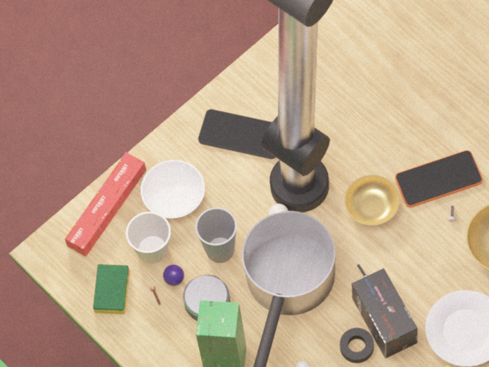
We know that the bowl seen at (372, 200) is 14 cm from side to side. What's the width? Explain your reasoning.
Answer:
Physical span = 14.0 cm (given)
There's nothing to calculate: the width is 14.0 cm.
